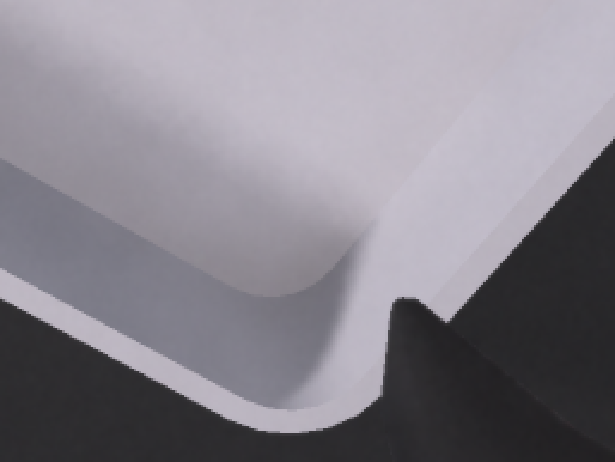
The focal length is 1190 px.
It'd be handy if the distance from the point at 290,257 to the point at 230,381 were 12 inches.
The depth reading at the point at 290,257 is 13 inches.
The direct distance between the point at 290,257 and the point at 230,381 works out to 2 inches.
